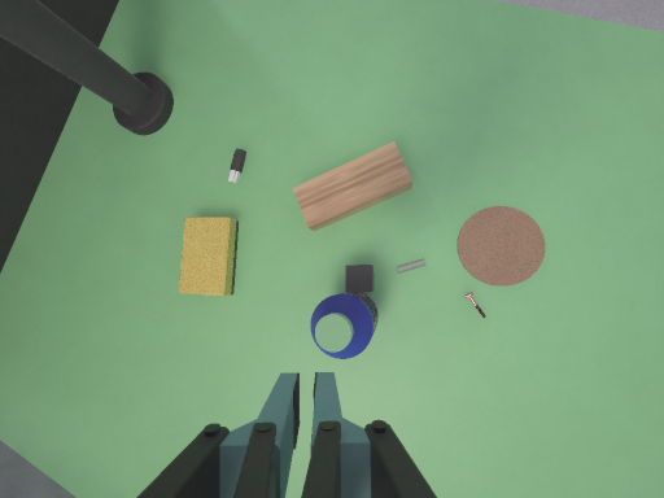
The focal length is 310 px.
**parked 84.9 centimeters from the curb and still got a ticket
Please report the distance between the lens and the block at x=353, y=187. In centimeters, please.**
36.8 centimeters.

